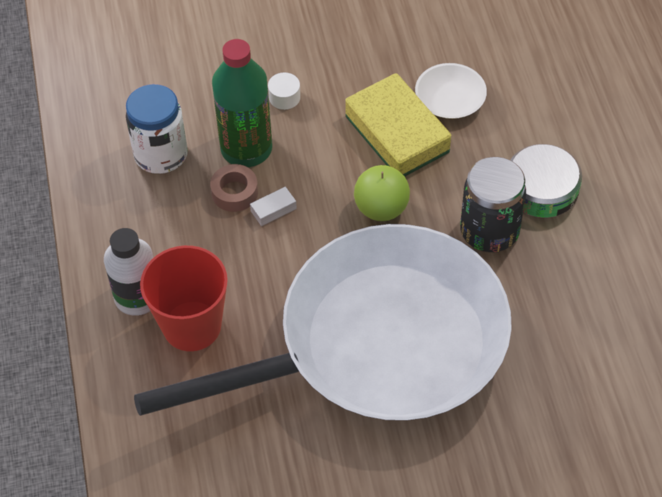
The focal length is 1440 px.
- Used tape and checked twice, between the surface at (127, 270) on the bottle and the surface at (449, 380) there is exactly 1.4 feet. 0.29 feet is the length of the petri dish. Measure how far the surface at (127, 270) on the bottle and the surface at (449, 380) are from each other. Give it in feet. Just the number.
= 1.4
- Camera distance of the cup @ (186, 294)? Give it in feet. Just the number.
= 6.2
